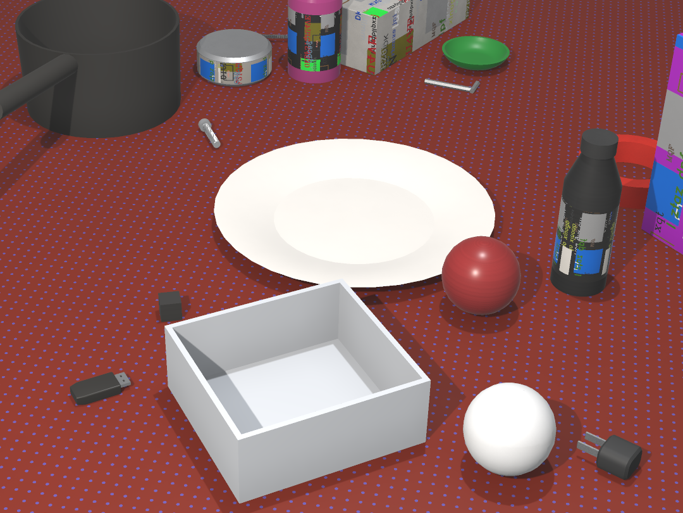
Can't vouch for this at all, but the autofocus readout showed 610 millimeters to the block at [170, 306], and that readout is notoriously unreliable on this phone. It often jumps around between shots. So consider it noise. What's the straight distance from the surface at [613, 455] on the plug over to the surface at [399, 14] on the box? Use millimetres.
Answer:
702 millimeters
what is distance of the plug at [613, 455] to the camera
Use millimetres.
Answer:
942 millimeters
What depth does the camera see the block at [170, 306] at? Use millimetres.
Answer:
1084 millimeters
